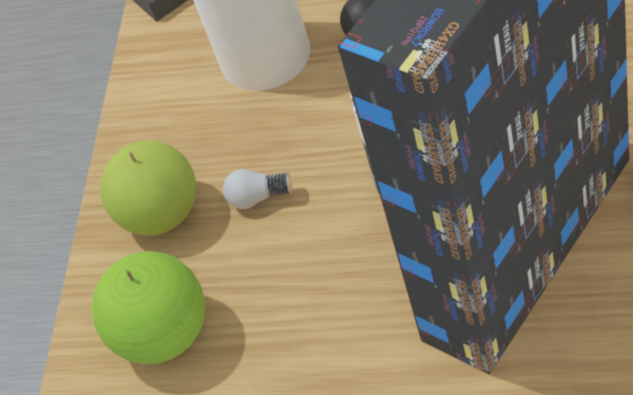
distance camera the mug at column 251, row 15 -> 96.5 cm
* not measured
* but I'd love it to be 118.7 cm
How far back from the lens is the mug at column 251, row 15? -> 96.5 cm
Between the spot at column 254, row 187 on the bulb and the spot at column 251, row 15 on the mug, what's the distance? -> 13 cm
